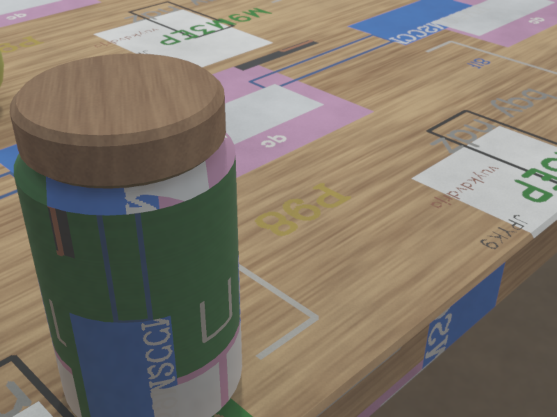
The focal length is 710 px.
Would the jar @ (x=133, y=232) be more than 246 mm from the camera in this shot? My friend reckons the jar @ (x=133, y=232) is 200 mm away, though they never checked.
Nope
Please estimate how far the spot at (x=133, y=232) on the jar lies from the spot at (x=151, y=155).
Roughly 21 mm
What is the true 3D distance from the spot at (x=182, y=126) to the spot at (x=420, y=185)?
Roughly 210 mm
